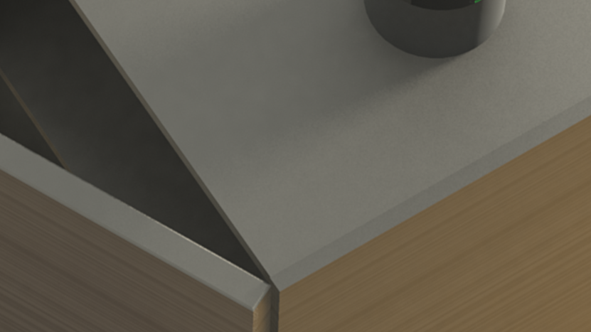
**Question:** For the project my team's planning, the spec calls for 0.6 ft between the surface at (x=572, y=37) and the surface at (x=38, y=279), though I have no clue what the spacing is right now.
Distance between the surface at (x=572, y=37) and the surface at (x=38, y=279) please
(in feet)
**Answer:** ~0.8 ft.

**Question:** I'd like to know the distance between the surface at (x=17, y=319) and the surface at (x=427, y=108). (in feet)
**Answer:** ~0.7 ft.

